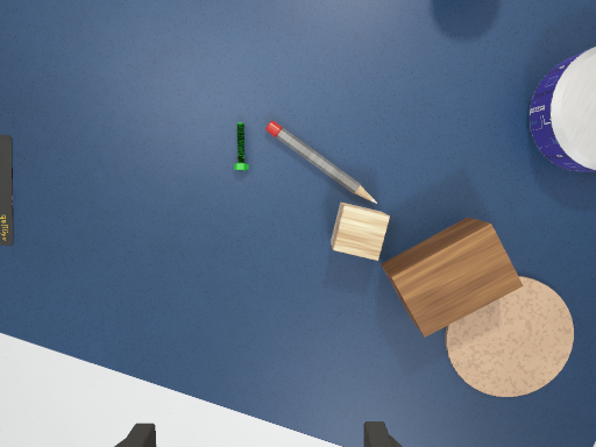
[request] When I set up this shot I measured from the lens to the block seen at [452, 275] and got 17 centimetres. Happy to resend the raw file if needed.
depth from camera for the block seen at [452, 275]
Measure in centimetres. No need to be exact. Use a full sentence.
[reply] The block seen at [452, 275] sits 17 centimetres from the camera.
